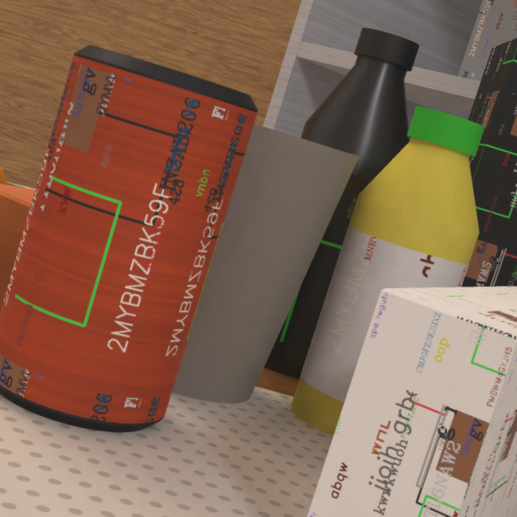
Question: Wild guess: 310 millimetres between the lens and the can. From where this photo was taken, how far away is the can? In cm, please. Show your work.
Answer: True size ≈ 6.4 cm
Edge pixels: (27, 218), (207, 273)
Apparent size = √((207 - 27)² + (273 - 218)²) = 188 px
Focal length ≈ 1080 px
Distance from the camera = focal length × true size / apparent size = 1080 × 6.4 / 188 = 36.8 cm
